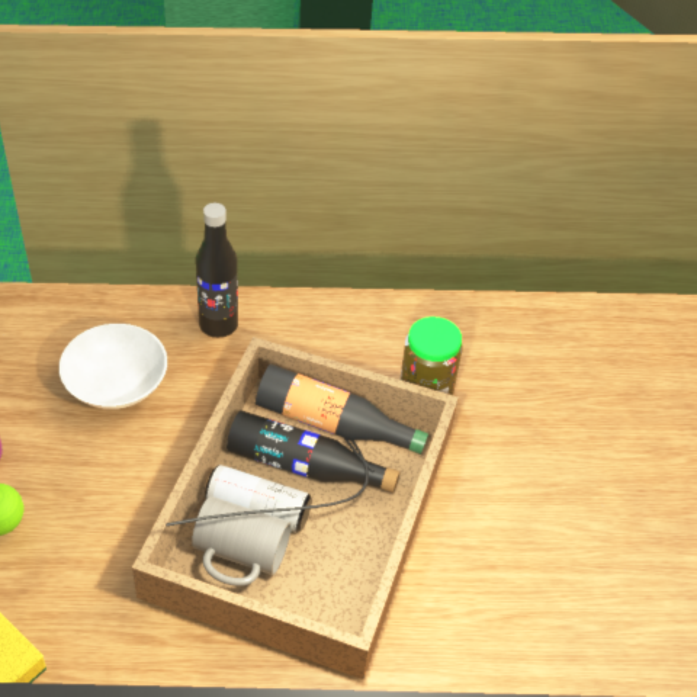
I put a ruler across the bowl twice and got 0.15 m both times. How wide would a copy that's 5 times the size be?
0.75 m

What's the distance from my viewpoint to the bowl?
1.71 m

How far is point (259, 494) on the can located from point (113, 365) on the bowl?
0.34 m

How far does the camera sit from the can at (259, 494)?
1.51 m

